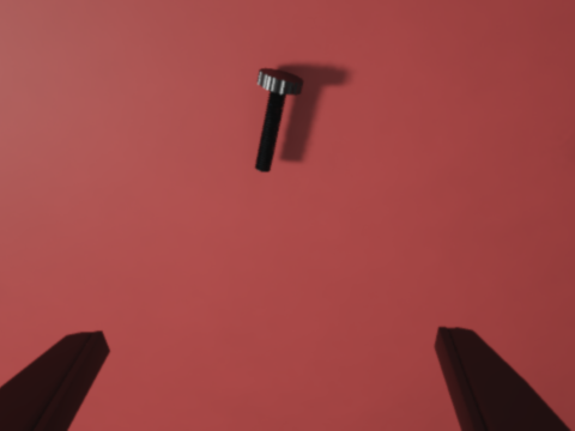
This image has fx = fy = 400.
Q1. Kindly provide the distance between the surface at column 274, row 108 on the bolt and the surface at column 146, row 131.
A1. 6.5 cm.

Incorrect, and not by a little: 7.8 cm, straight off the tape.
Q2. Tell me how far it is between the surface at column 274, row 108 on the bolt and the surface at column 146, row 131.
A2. 7.8 cm.

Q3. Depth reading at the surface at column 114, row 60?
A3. 21.5 cm.

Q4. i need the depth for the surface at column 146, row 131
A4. 23.4 cm.

